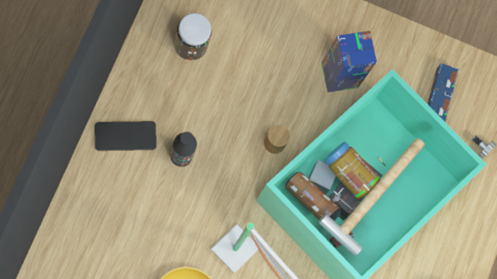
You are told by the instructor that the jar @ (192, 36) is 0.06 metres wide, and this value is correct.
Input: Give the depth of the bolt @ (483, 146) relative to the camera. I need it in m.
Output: 2.37 metres
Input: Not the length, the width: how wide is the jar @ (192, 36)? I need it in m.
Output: 0.06 metres
